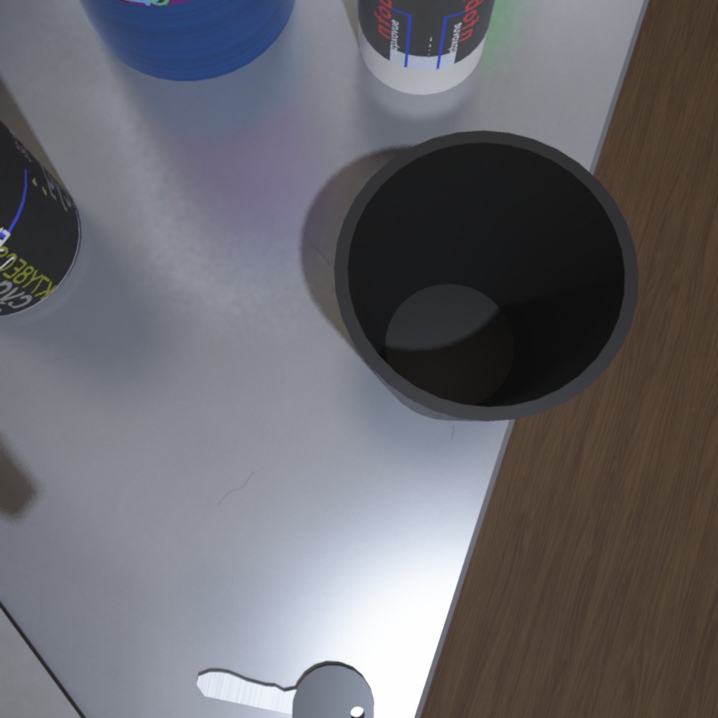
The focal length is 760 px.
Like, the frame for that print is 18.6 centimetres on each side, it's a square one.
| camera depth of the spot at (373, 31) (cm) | 24 |
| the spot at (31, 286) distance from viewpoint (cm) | 23.3 |
